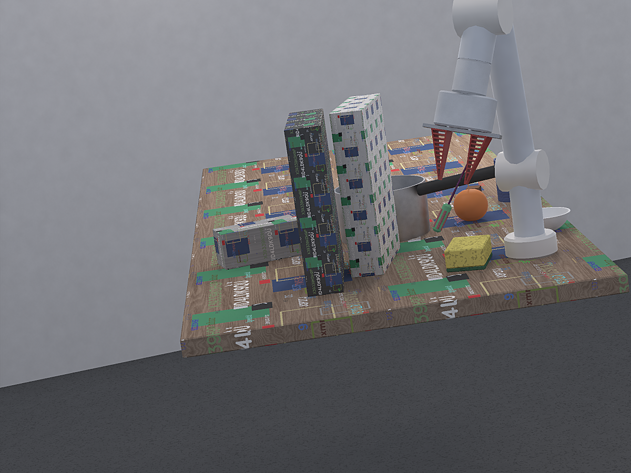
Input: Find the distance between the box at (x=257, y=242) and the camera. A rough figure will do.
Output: Around 2.9 meters
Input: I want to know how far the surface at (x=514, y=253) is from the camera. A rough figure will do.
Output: Around 2.7 meters
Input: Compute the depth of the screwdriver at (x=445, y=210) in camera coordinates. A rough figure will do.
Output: Around 2.4 meters
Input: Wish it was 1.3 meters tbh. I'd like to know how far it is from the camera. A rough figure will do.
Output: Around 2.4 meters
